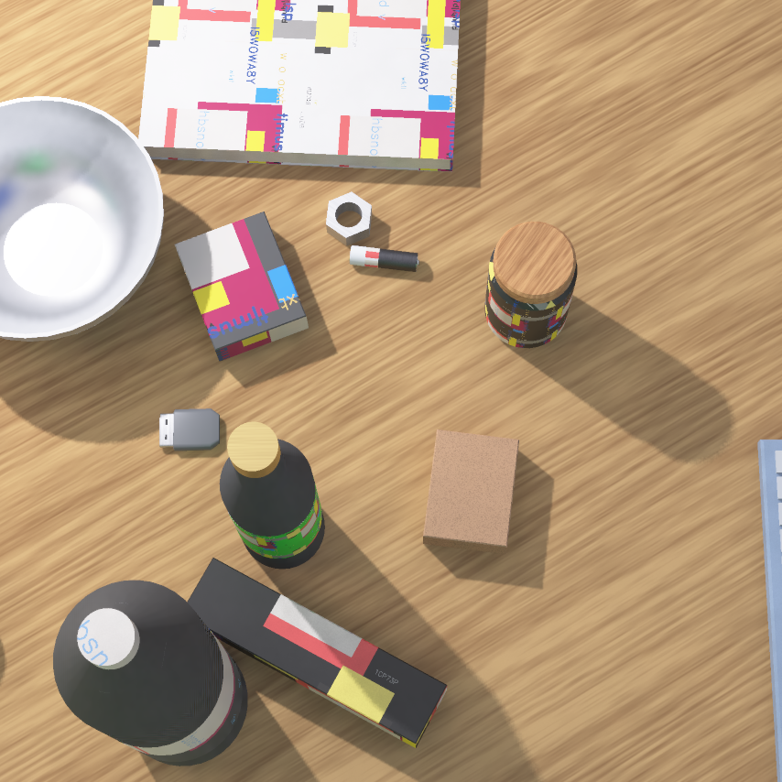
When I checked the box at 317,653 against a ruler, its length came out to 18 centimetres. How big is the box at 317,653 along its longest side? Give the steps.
True span ≈ 18.0 cm (from the question)
There's nothing to calculate: the length is 18.0 cm.
